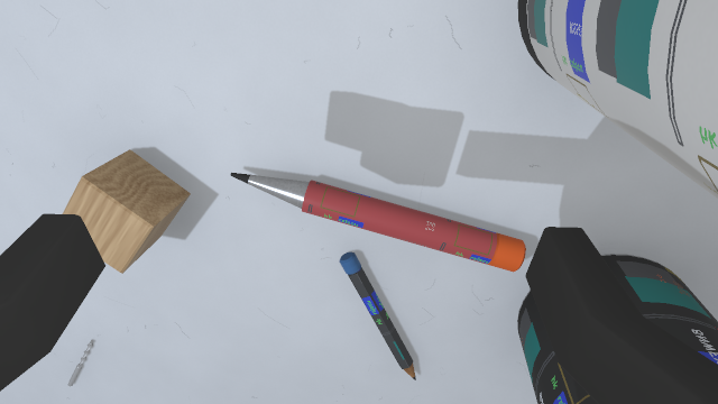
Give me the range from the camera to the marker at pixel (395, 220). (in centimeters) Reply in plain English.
Approximately 17.8 centimeters.
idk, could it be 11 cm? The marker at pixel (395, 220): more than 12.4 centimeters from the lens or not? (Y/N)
Y
